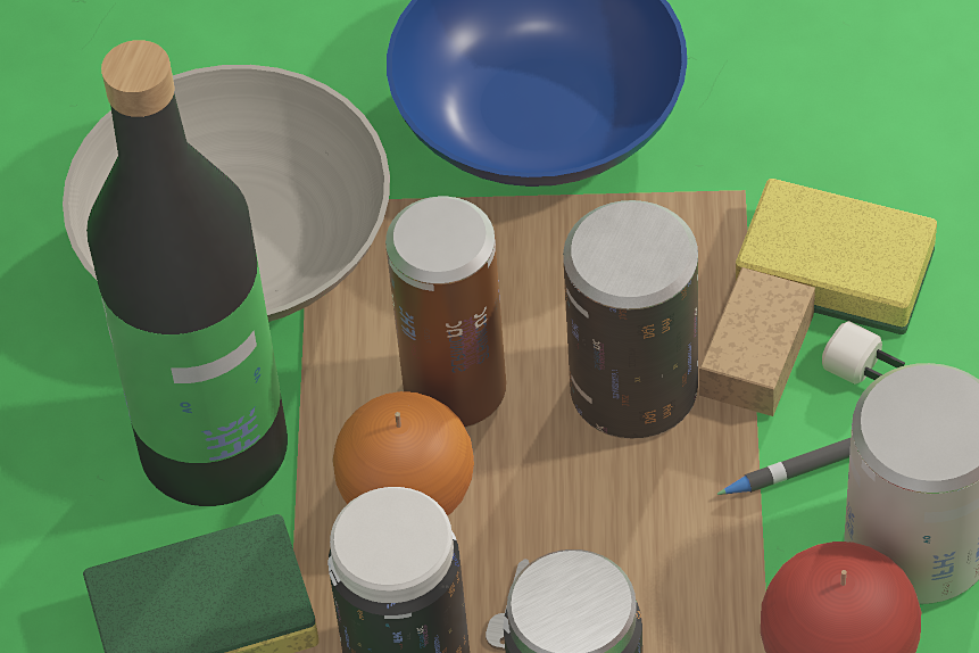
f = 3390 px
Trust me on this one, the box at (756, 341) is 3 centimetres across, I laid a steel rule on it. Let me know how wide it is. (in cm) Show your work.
Actual size ≈ 3.0 cm (given)
No estimate is needed, so the answer is 3.0 cm.
